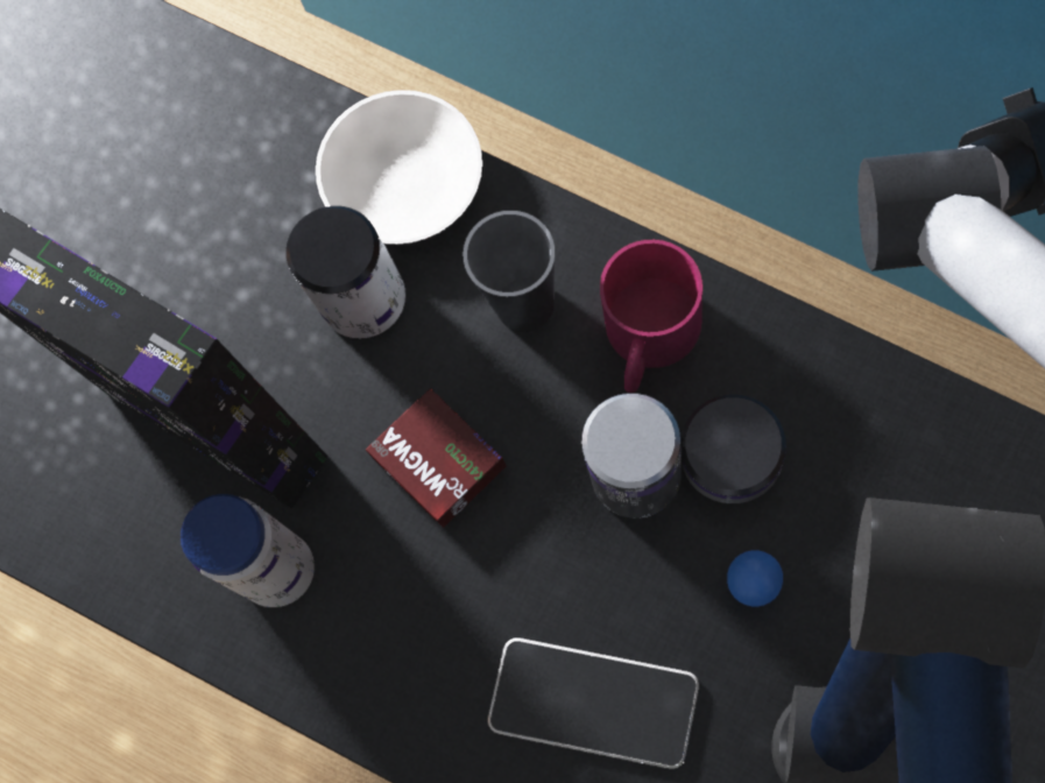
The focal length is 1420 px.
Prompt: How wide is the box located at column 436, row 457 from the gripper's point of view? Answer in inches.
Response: 3.6 inches

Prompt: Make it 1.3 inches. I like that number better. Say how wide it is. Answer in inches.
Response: I'd put it at 3.6 inches.

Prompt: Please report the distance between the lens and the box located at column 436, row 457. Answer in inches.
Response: About 45.2 inches.

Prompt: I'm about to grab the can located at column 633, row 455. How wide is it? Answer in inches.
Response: Roughly 2.8 inches.

